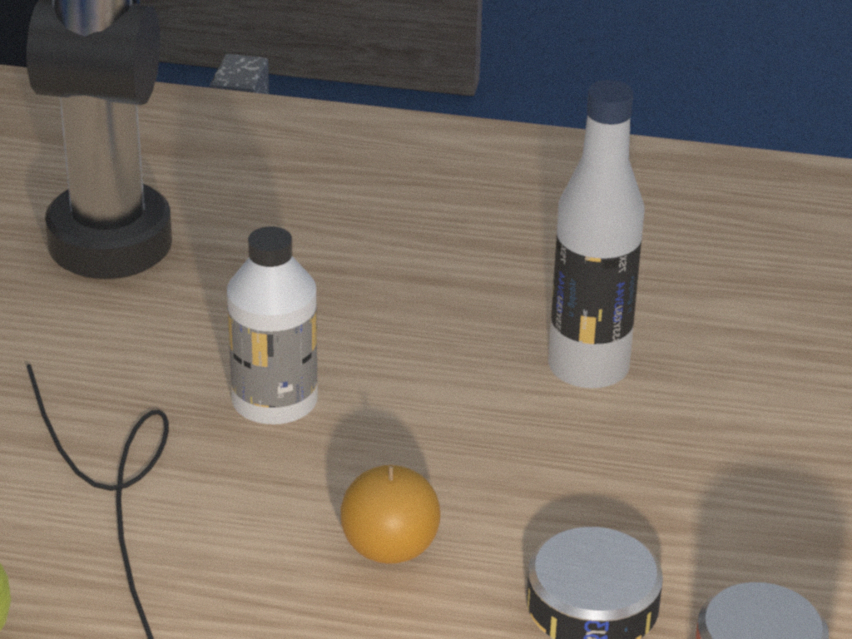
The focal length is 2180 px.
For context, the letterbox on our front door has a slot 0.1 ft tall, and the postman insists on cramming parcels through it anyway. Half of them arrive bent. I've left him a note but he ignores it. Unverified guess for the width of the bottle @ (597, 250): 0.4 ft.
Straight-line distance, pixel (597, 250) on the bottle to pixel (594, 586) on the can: 0.8 ft.
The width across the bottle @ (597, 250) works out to 0.2 ft.
